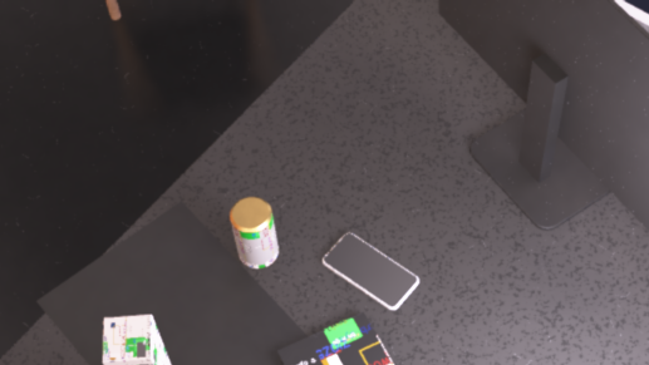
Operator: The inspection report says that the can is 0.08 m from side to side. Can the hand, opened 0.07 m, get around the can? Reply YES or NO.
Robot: NO
